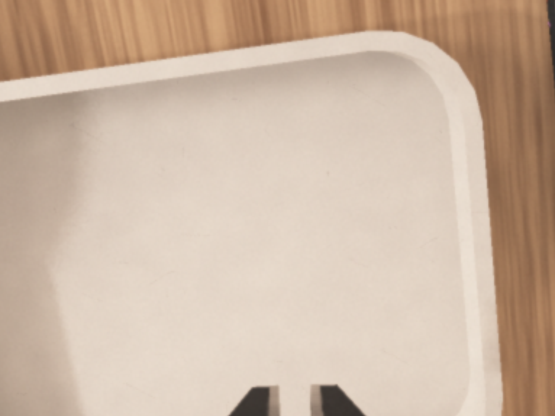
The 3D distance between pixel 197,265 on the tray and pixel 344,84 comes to 0.06 m.
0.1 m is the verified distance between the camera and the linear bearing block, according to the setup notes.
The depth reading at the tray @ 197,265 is 0.18 m.
